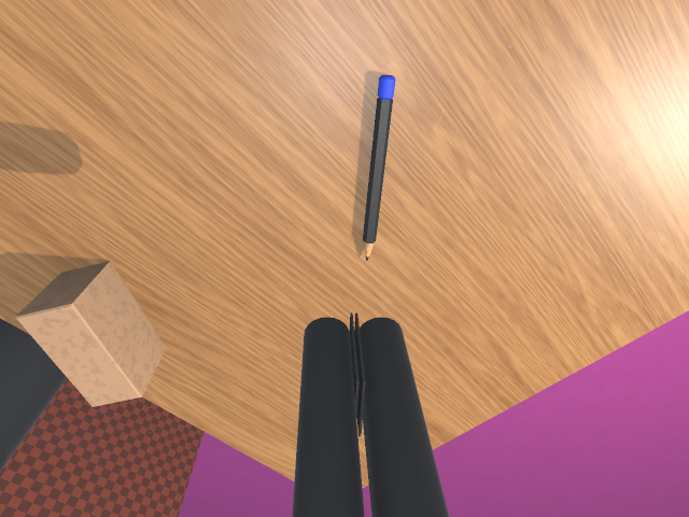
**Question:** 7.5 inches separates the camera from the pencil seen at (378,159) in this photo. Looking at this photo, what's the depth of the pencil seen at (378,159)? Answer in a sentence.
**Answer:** The z-distance from the camera to the pencil seen at (378,159) is 7.5 inches.

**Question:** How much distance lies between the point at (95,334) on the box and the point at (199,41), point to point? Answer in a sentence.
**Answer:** The direct distance between the point at (95,334) on the box and the point at (199,41) works out to 5.6 inches.

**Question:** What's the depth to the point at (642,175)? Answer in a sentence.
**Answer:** Relative to the camera, the point at (642,175) sits at a depth of 8.1 inches.

